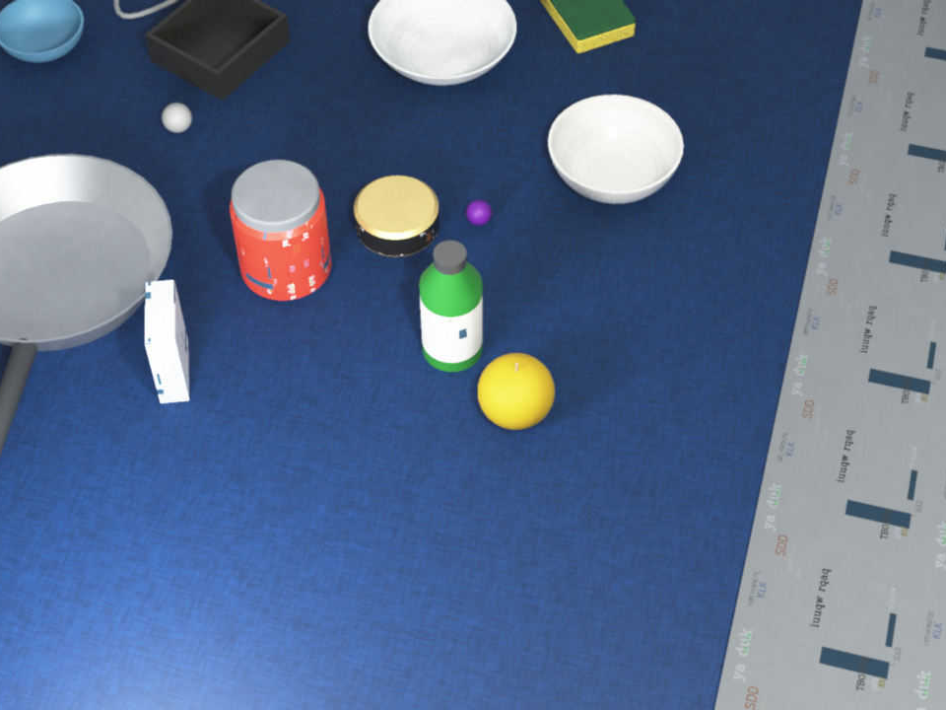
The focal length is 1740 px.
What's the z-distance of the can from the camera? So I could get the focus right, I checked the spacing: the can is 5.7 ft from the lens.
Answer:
5.7 ft
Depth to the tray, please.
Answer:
6.3 ft
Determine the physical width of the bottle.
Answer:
0.2 ft
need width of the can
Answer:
0.3 ft
